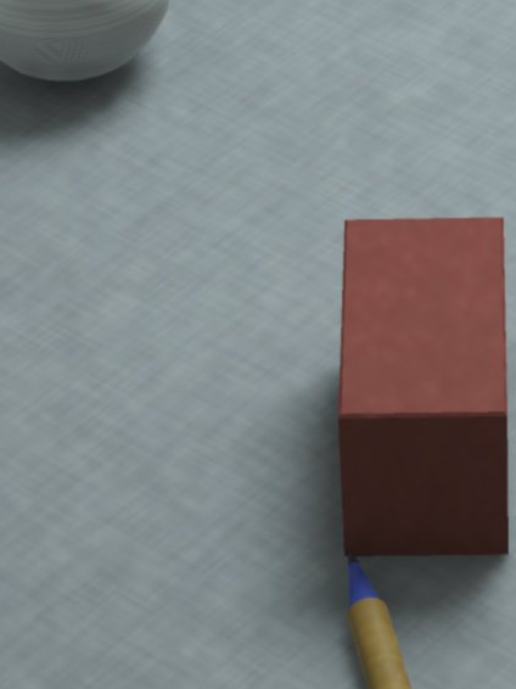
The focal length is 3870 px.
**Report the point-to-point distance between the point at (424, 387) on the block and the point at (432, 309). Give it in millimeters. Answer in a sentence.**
I'd say 27 millimeters.

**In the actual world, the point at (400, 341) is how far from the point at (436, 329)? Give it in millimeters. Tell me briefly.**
About 9 millimeters, straight-line.

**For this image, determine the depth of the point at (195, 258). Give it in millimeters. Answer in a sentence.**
The point at (195, 258) sits about 946 millimeters away.

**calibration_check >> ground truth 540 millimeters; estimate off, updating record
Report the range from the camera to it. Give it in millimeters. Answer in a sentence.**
You said it's 540 millimeters.

